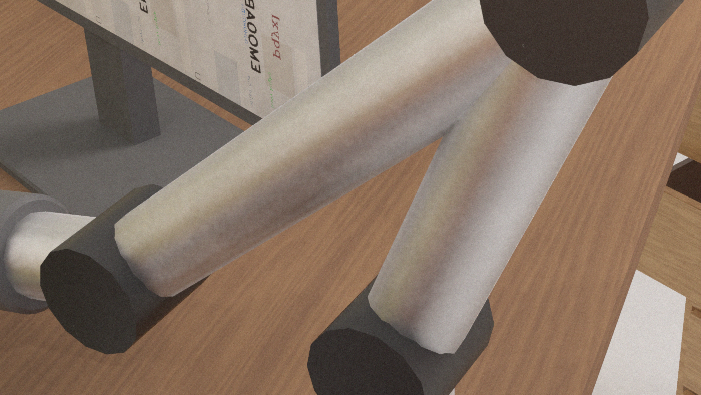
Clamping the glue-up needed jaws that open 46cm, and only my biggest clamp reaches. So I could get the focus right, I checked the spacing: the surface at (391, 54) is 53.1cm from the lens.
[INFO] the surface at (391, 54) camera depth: 53.1cm
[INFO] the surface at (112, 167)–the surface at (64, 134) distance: 7.7cm
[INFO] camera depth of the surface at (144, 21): 96.6cm
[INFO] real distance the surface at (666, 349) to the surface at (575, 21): 180.4cm
